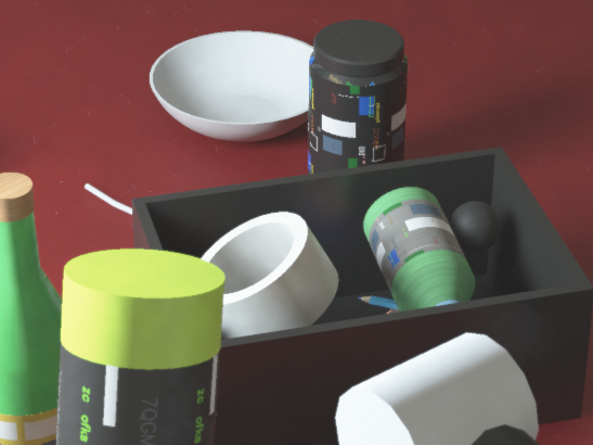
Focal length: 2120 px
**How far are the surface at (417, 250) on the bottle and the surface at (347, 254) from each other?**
Approx. 12 cm.

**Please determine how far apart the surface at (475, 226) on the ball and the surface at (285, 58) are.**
Approx. 42.2 cm.

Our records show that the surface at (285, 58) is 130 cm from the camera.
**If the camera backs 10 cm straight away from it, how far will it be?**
140 cm.

